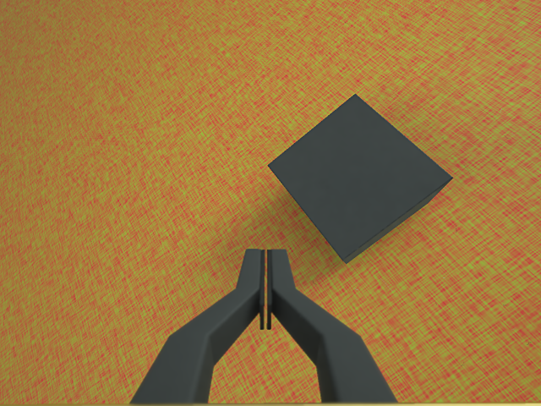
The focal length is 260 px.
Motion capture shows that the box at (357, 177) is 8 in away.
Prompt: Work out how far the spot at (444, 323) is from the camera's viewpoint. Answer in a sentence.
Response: Relative to the camera, the spot at (444, 323) sits at a depth of 8.7 in.

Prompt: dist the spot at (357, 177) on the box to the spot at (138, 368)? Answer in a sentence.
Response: In the real scene, the spot at (357, 177) on the box and the spot at (138, 368) are separated by 12.6 in, point to point.

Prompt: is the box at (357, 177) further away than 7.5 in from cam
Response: Yep

